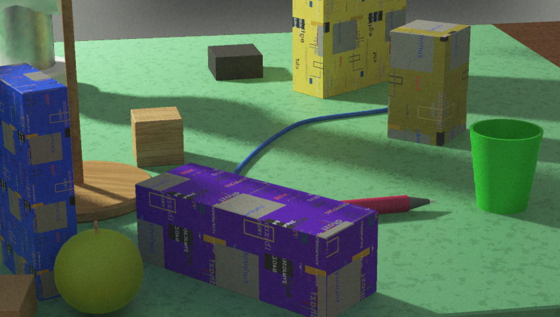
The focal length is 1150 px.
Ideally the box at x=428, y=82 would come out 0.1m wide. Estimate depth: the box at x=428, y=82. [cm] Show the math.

Real size ≈ 9.6 cm
Opposite edges: (389, 81), (468, 84)
Size in the image = √((468 - 389)² + (84 - 81)²) = 79 px
Distance = focal length × real size / size in the image = 1150 × 9.6 / 79 = 139.7 cm
